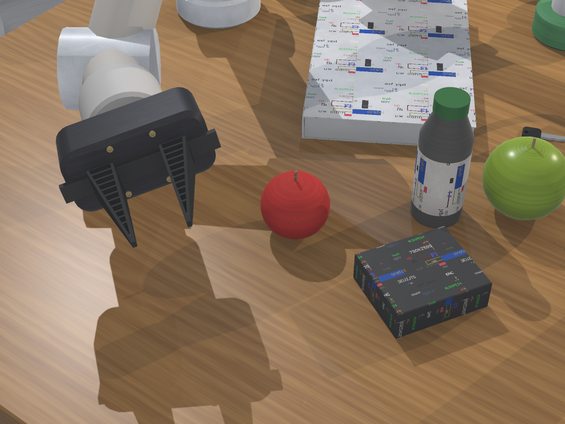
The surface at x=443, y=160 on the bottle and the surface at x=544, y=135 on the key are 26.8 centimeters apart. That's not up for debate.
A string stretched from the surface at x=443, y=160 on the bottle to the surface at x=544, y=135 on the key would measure 26.8 centimeters.
